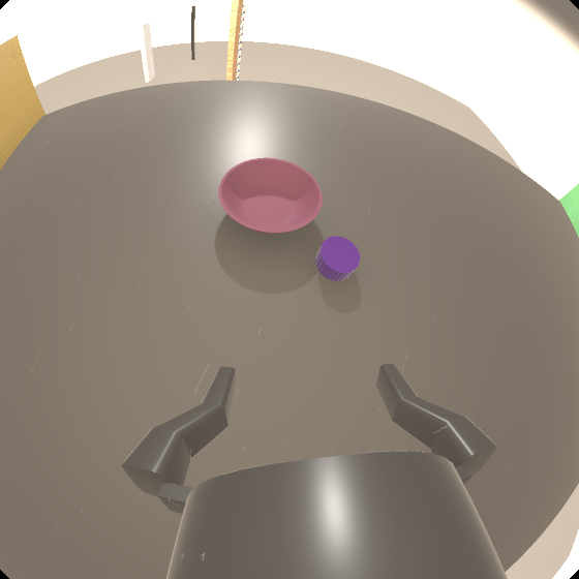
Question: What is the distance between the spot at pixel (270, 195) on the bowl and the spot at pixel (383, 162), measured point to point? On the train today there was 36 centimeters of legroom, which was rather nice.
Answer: 19.9 centimeters

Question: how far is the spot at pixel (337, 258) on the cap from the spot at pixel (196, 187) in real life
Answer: 17.2 centimeters

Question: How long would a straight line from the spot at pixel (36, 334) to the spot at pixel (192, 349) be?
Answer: 18 centimeters

